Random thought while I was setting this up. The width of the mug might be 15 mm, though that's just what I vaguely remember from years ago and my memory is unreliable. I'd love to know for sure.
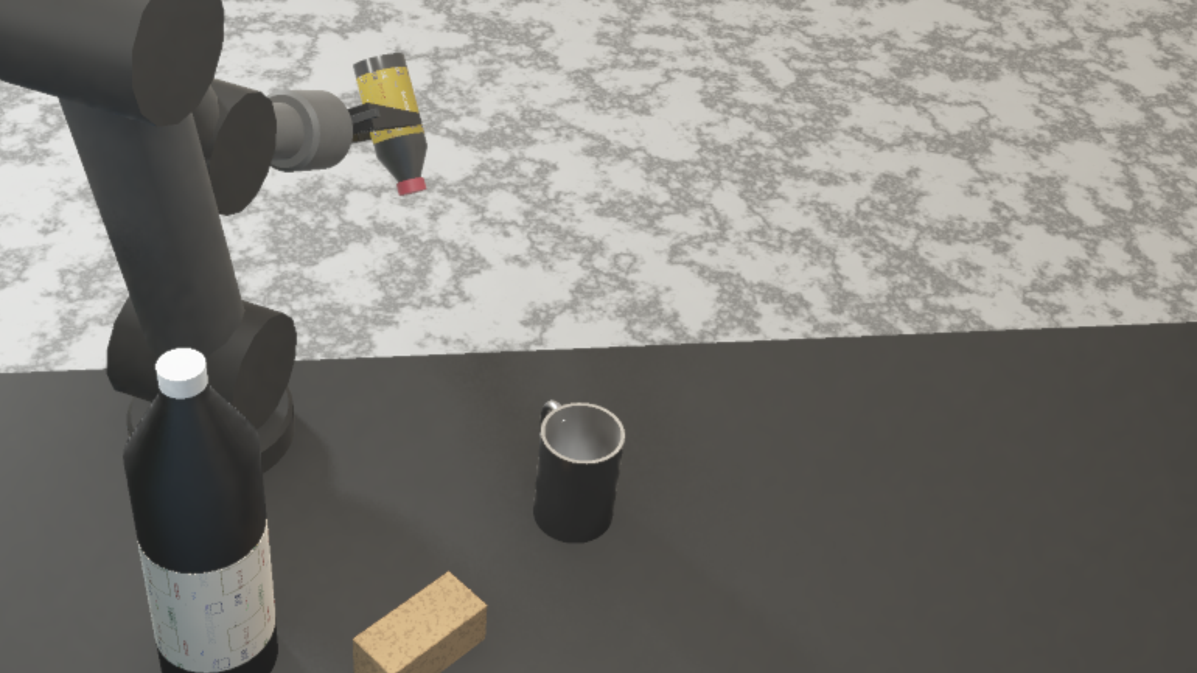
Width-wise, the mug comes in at 70 mm.
